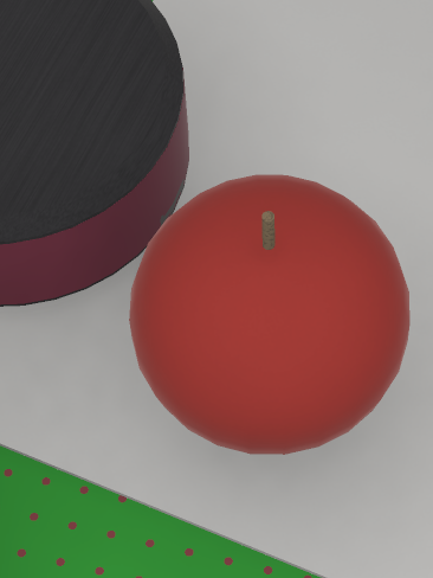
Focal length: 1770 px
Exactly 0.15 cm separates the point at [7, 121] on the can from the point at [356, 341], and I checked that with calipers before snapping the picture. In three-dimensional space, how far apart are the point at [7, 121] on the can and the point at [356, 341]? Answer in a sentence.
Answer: It looks closer to 9.9 cm, so I'd double-check that 0.15 cm.
